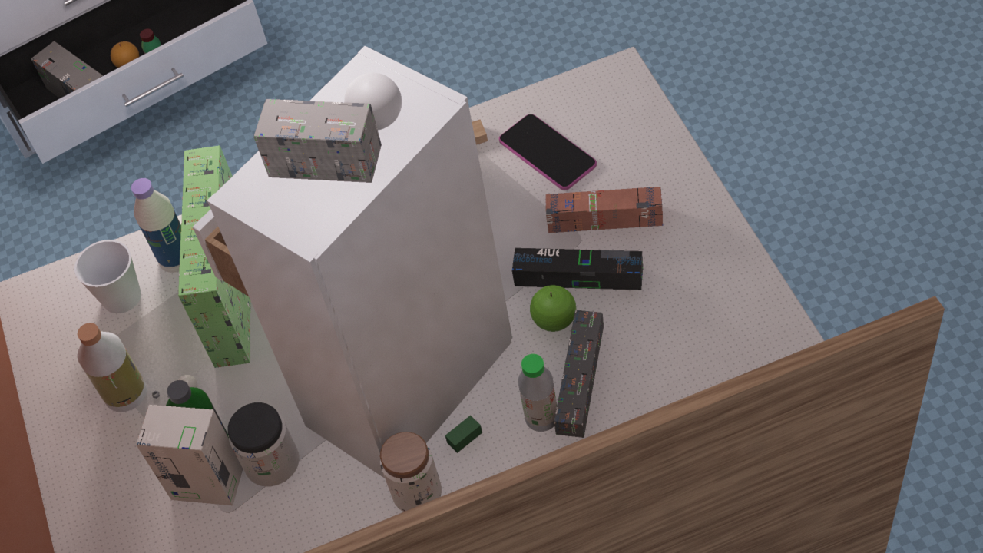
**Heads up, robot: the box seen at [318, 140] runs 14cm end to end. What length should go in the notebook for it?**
14cm.

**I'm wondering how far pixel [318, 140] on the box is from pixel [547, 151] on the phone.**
76cm.

